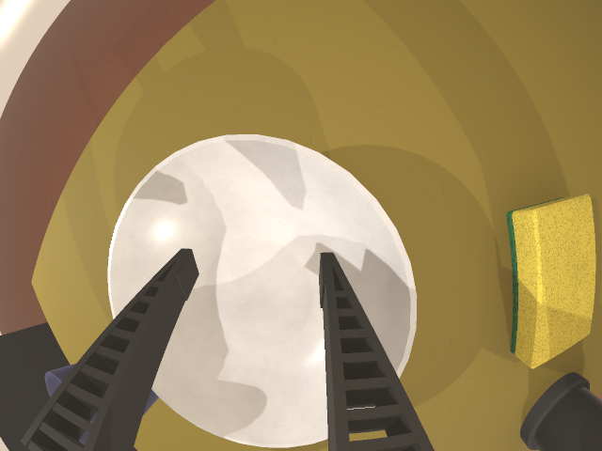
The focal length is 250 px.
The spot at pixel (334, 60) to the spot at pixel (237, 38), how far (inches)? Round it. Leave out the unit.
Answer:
3
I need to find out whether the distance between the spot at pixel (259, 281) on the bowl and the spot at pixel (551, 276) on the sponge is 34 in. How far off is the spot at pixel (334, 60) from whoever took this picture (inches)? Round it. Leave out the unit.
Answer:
6
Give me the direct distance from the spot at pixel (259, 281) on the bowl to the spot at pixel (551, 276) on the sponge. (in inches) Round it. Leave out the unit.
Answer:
8
